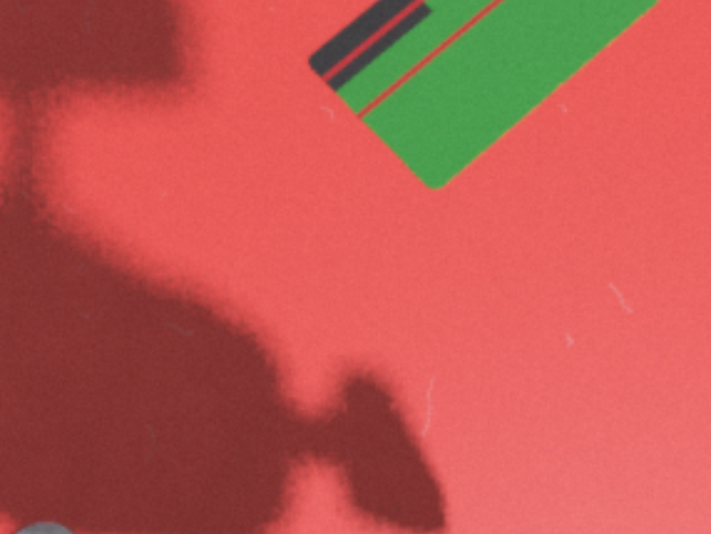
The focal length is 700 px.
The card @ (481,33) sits 19.7cm from the camera.
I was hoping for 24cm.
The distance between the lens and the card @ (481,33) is 19.7cm.
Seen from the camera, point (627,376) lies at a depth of 17.4cm.
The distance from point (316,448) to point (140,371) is 5cm.
